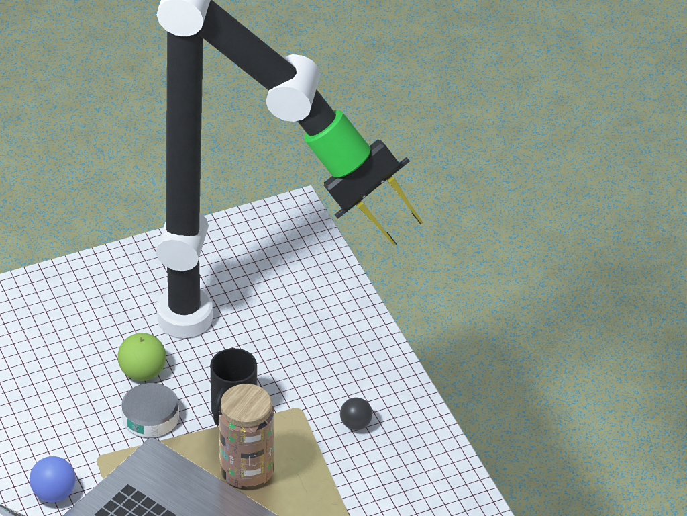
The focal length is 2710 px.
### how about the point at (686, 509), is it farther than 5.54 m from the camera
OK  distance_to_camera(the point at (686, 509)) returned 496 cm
Nope.

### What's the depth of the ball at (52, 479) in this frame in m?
3.87 m.

